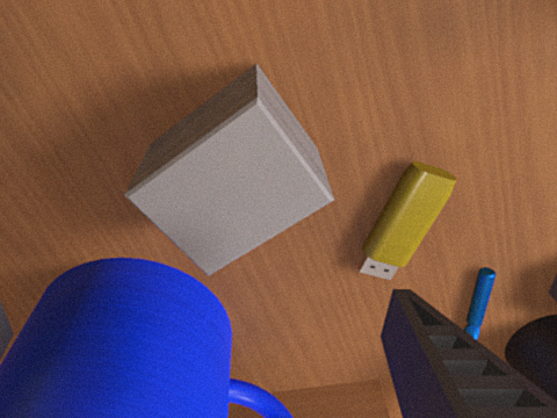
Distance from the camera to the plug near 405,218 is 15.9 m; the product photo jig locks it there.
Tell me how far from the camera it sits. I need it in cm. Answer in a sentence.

Roughly 15.9 centimeters. The 15.9 m figure must have the wrong number or unit.

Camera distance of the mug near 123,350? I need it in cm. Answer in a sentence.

It's about 13.6 centimeters away.

